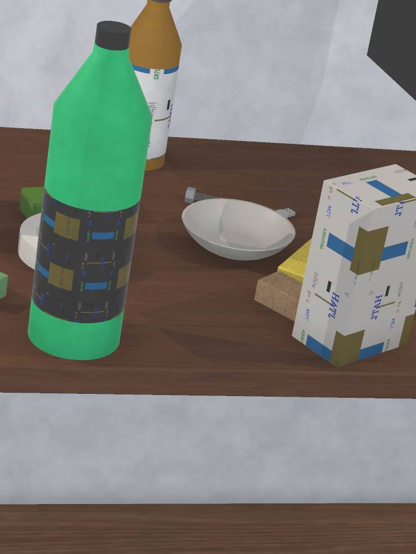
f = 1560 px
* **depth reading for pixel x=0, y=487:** 2.3 metres
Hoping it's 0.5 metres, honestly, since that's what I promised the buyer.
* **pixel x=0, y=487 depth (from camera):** 2.3 metres
